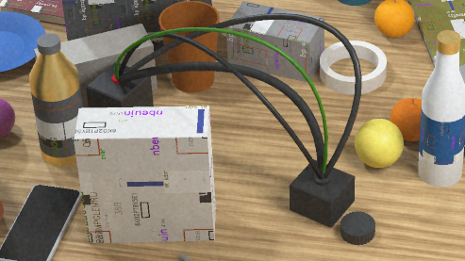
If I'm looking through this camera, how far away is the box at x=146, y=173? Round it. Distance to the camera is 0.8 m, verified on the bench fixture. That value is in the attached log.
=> 0.8 m
